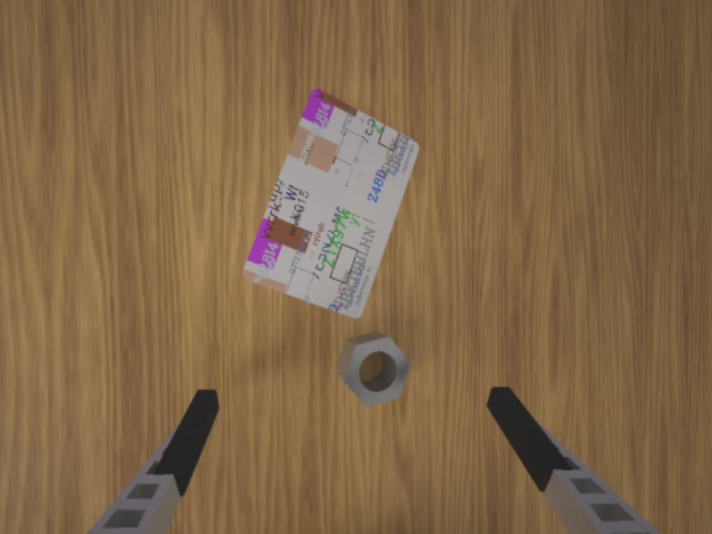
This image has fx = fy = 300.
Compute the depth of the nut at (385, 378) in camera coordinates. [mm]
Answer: 130
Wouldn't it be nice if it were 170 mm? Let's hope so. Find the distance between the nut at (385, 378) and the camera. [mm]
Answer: 130
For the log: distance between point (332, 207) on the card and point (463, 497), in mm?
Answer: 154
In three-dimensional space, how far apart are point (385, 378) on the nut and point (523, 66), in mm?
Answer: 171
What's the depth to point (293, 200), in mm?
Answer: 126
